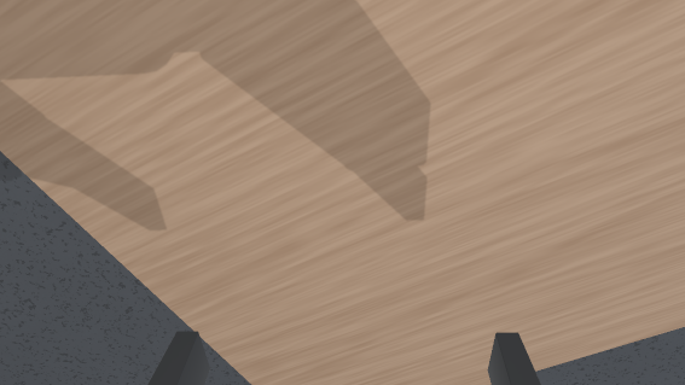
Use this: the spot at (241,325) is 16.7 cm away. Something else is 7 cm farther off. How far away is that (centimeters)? 23.7 cm
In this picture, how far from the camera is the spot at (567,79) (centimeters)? 11.4 cm
